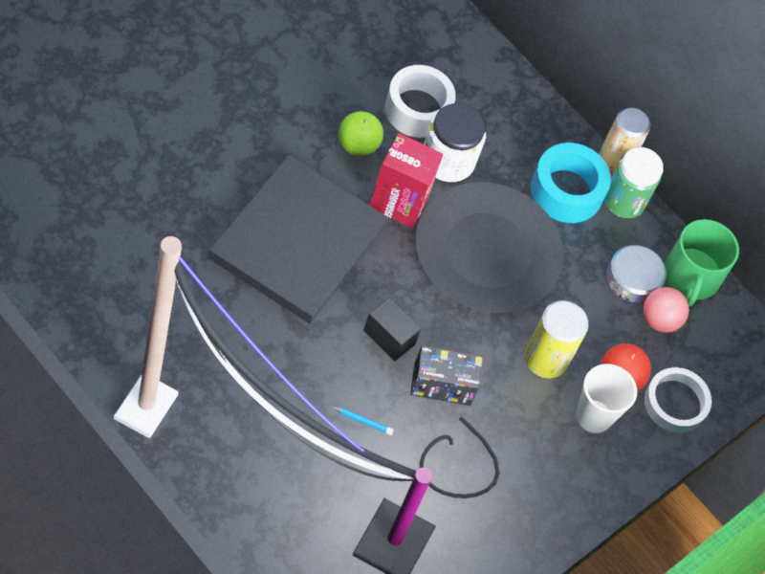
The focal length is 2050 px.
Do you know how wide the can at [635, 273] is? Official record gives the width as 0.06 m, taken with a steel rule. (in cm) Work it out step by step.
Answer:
Real span ~ 6.0 cm, as given
There's nothing to calculate: the width is 6.0 cm.
